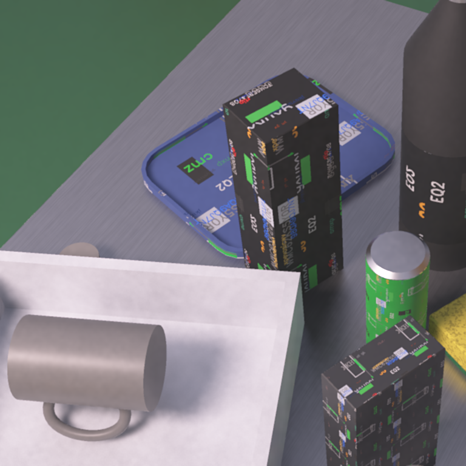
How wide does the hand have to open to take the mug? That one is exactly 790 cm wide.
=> I think there's been a mix-up: it looks like 12.9 cm, not 790 cm.
